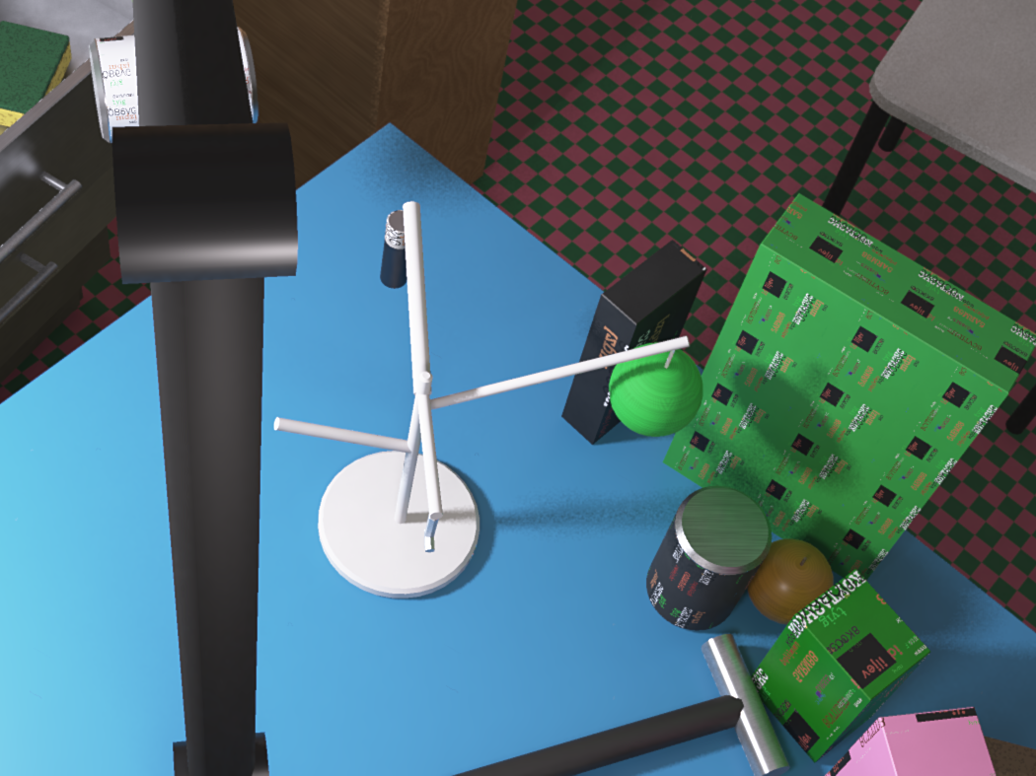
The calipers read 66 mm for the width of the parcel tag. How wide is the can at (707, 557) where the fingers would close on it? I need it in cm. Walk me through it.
Distance ≈ 118.3 cm
Endpoints: (664, 536), (751, 580)
Apparent span = √((751 − 664)² + (580 − 536)²) = 97 px
Focal length ≈ 1600 px
True span = distance × apparent span / focal length = 118.3 × 97 / 1600 = 7.2 cm
